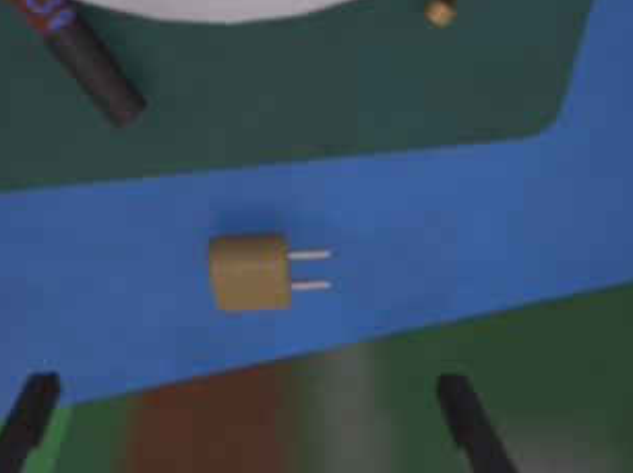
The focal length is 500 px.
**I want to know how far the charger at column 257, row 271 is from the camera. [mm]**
207 mm

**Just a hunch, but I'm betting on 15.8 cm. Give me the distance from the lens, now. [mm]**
207 mm

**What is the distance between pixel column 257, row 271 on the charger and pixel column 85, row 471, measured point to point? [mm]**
487 mm

